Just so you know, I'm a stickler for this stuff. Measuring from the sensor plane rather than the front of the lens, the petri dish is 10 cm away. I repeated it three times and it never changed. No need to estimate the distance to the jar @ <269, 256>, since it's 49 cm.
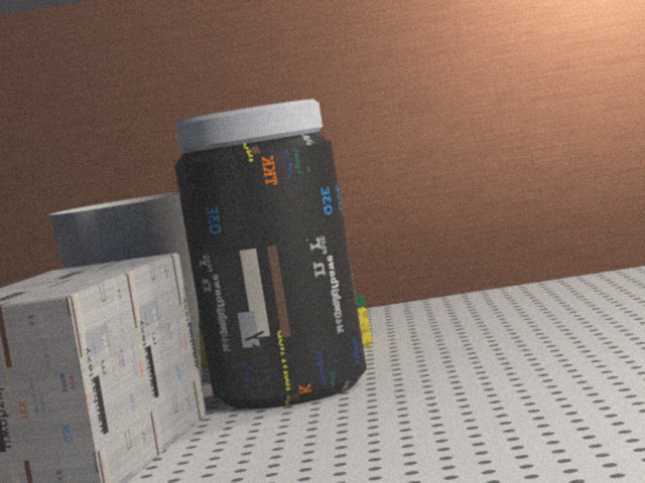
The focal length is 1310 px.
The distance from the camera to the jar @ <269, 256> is 49 cm.
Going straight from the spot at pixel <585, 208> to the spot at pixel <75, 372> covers 63.7 cm.
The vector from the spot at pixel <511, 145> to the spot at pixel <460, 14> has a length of 10.4 cm.
